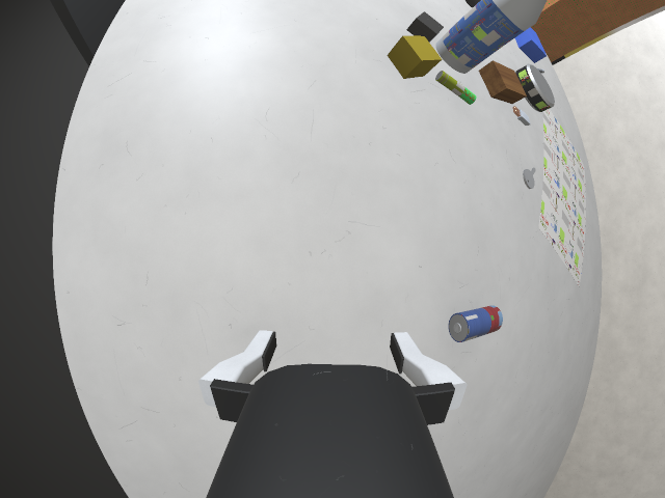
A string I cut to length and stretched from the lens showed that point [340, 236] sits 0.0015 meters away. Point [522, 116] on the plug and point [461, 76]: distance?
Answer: They're about 0.117 meters apart.
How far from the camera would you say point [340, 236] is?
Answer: It looks closer to 0.182 meters, so I'd double-check that 0.0015 meters.
